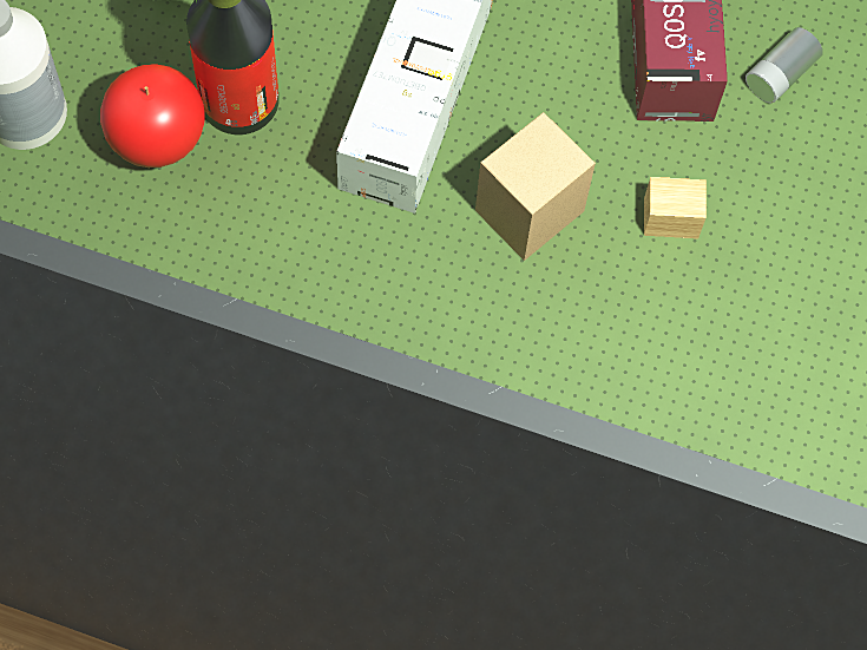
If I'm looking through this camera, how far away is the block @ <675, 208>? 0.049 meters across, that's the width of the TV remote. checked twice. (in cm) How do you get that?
Actual span ~ 4.8 cm
Edges: (644, 207), (704, 207)
Apparent span = 704 - 644 = 60 px
Focal length ~ 1990 px
Distance = focal length * actual span / apparent span = 1990 * 4.8 / 60 = 159.2 cm
